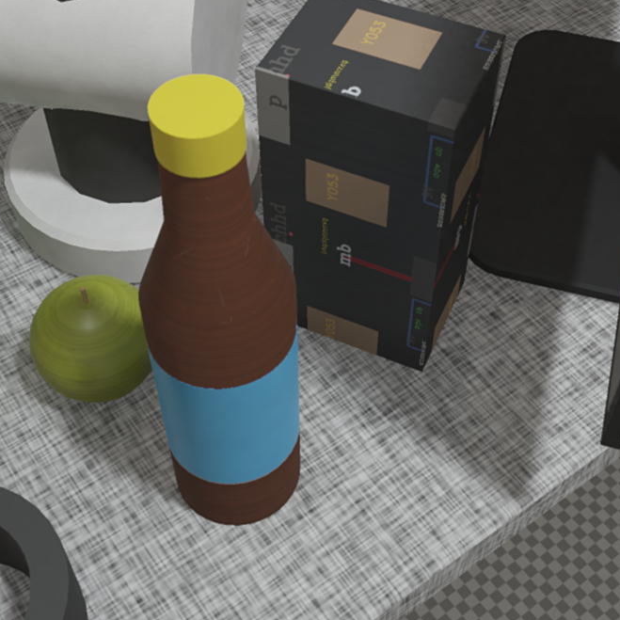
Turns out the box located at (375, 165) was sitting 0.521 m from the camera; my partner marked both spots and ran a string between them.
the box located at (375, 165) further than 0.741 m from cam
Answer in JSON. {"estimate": false}
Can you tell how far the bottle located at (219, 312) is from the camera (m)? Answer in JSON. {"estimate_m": 0.44}
